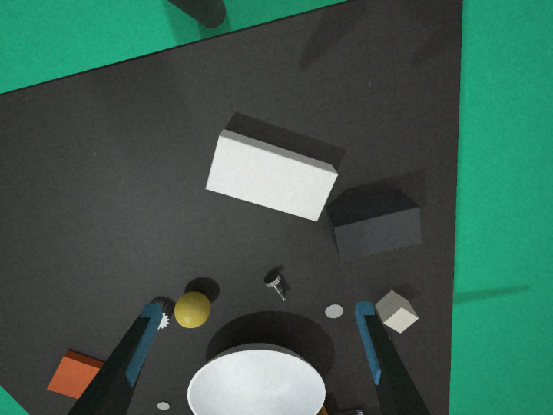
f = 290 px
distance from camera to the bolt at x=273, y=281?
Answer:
12.9 inches
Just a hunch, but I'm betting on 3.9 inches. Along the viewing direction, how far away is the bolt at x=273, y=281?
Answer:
12.9 inches
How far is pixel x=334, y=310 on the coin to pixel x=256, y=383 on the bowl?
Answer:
6.6 inches
